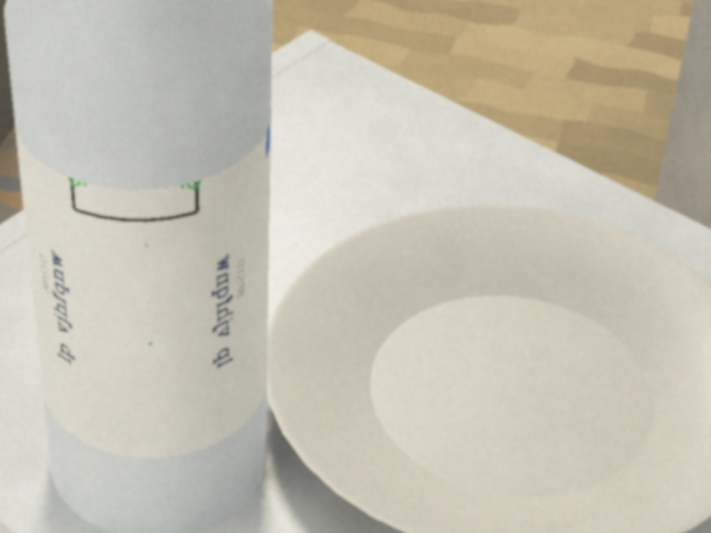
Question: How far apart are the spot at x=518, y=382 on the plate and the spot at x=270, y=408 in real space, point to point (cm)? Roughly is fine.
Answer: 9 cm

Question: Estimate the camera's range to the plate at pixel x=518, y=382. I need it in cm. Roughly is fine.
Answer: 64 cm

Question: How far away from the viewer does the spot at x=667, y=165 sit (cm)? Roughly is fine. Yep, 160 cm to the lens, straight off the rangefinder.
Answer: 160 cm

